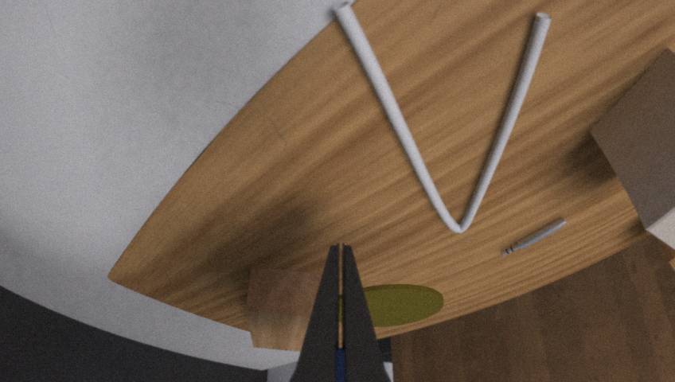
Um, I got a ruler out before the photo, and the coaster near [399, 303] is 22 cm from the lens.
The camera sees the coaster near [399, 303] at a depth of 22 cm.
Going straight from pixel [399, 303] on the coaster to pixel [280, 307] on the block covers 8.9 cm.
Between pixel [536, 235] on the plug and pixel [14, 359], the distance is 62.7 cm.
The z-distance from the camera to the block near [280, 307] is 17.2 cm.
